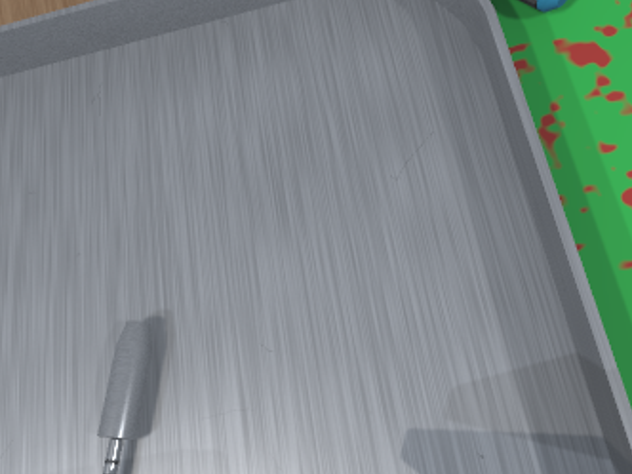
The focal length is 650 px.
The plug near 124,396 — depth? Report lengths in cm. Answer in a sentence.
I'd say 16.8 centimeters.
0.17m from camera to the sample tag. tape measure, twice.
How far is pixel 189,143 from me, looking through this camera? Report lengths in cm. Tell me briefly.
Around 20.4 centimeters.
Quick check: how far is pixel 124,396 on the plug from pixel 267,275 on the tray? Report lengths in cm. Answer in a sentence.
My estimate is 4.9 centimeters.
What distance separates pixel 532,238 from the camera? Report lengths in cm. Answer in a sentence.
The camera is 17.4 centimeters from pixel 532,238.
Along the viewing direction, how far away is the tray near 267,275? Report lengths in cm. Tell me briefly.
Estimated at 18.4 centimeters.
